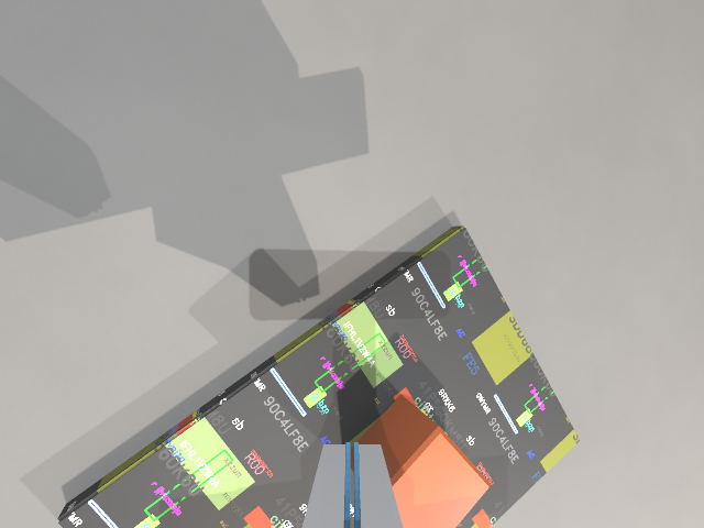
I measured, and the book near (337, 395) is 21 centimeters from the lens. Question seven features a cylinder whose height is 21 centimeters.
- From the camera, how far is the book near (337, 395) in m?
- 0.21 metres
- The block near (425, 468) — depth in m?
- 0.179 metres
